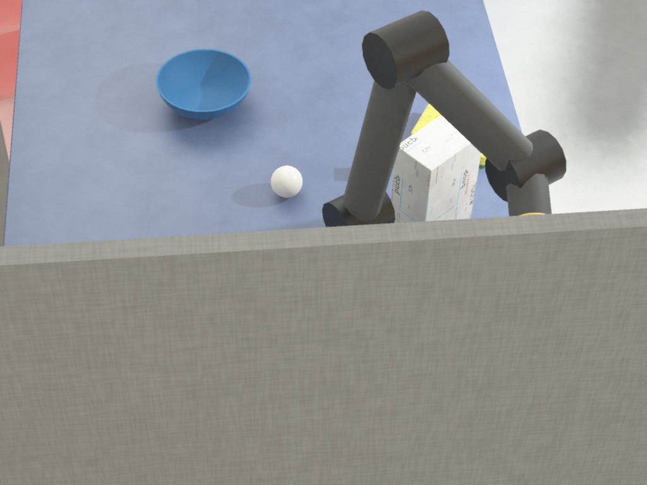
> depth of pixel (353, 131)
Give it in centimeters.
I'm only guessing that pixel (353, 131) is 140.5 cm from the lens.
Approximately 187.5 cm
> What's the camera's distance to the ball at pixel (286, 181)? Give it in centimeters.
Approximately 175.4 cm
